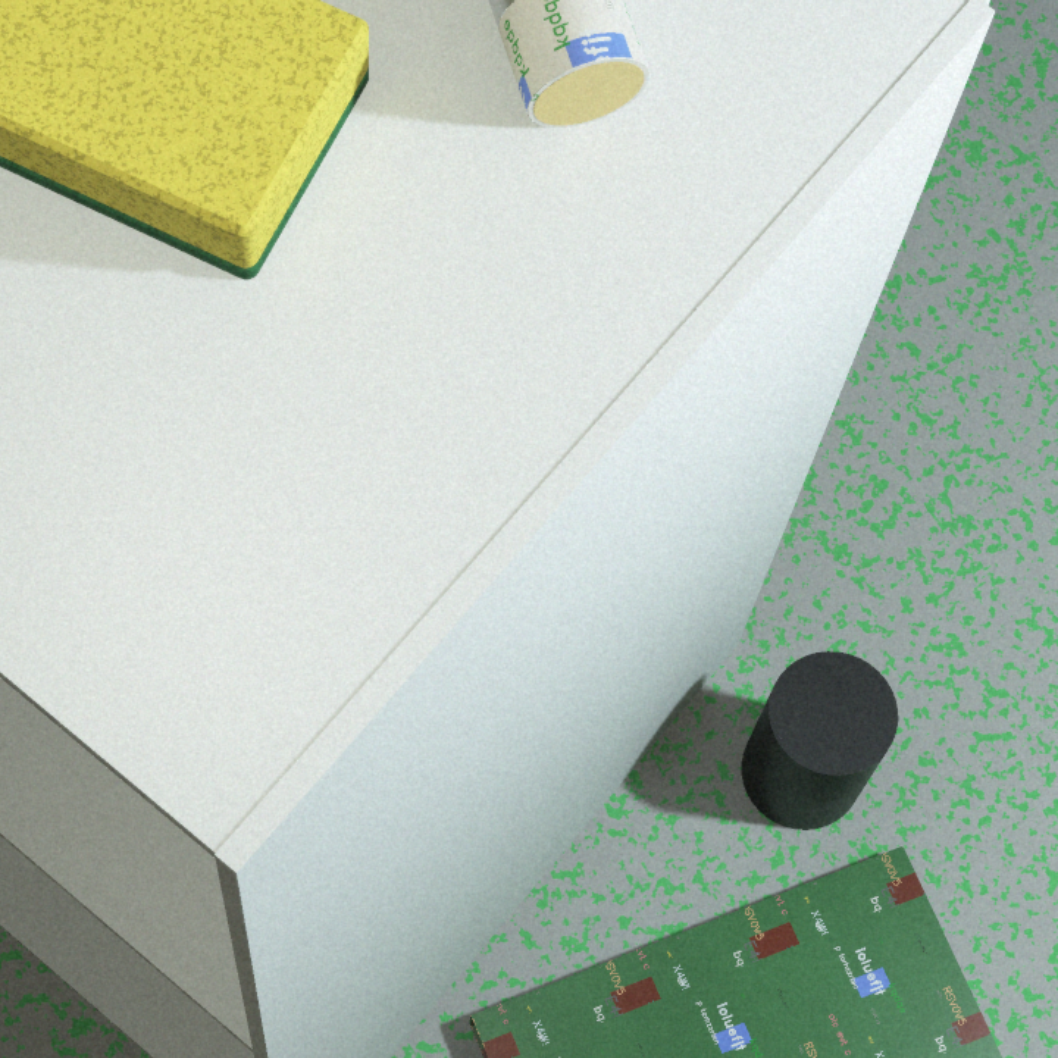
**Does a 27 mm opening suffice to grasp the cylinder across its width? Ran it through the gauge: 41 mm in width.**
nope

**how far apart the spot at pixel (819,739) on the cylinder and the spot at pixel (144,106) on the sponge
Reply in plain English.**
Straight line: 438 mm.

